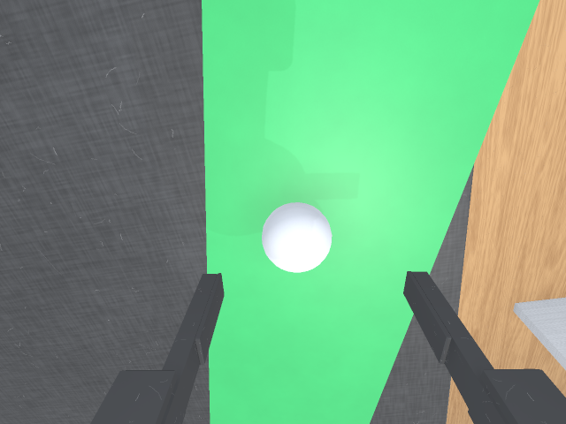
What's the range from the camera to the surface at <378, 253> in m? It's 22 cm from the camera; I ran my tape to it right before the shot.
0.22 m

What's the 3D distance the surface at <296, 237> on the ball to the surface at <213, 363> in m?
approx. 0.182 m

